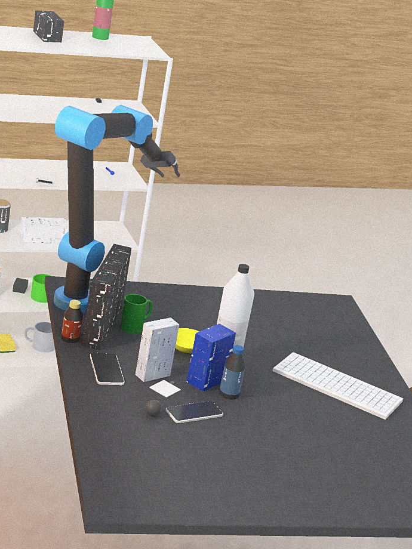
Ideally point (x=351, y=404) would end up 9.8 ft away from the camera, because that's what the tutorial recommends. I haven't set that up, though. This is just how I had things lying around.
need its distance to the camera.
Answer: approx. 11.4 ft
